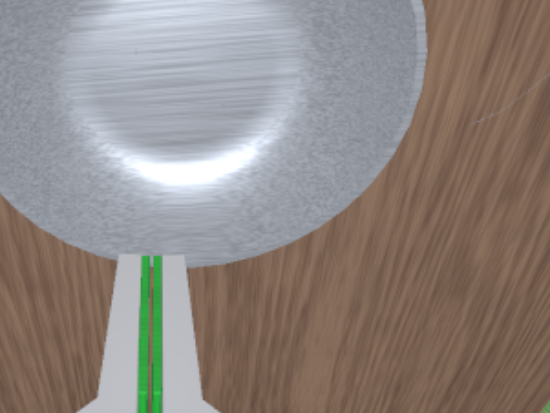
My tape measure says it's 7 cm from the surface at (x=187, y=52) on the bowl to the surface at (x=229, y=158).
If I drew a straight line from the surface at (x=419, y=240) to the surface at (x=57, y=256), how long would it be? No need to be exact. 24 cm.
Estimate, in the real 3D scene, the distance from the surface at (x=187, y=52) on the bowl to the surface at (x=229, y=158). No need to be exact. 7 cm.
